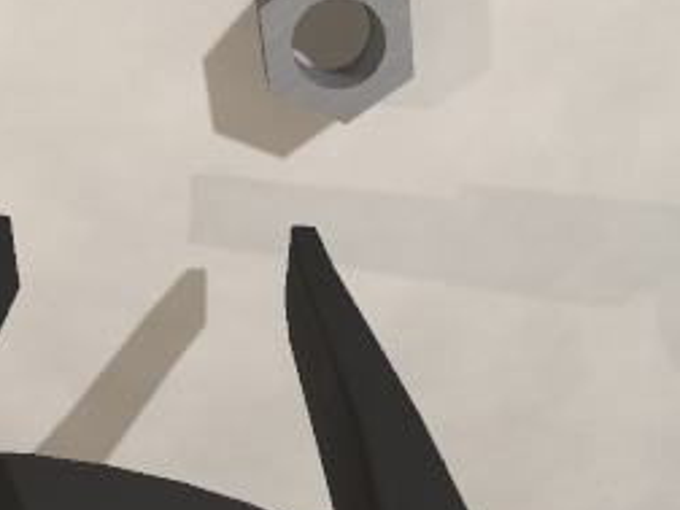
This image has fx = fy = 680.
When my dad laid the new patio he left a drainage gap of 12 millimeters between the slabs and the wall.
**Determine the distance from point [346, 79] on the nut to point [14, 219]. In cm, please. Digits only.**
9.4

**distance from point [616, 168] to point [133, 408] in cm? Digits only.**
16.3

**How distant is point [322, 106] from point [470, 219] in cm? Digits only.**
6.2

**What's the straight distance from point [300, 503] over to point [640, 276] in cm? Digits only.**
14.1

